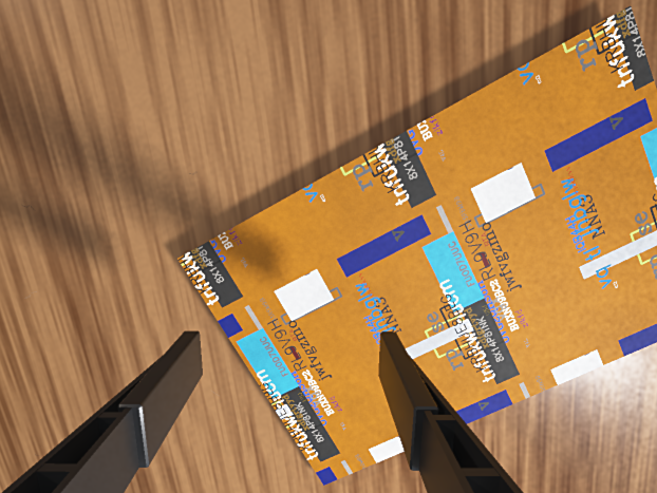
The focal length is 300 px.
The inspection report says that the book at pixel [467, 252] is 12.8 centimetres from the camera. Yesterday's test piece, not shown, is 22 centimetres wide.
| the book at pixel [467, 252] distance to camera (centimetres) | 12.8 |
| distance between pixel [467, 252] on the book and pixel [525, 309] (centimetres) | 3.7 |
